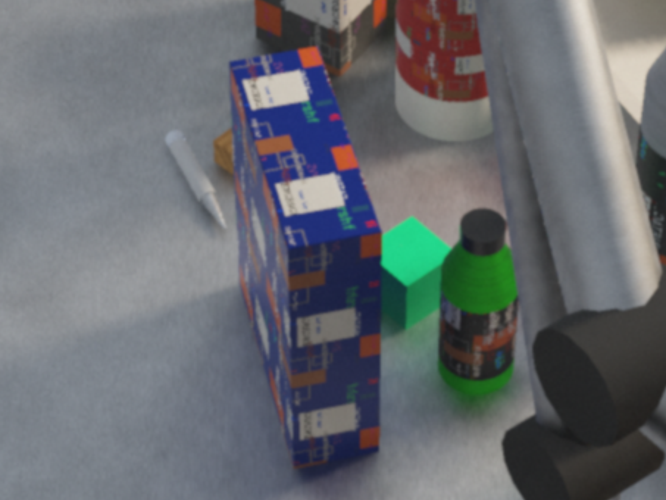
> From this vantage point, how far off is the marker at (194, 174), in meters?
1.89
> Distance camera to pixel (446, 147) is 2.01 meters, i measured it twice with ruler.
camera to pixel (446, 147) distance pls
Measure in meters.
2.01
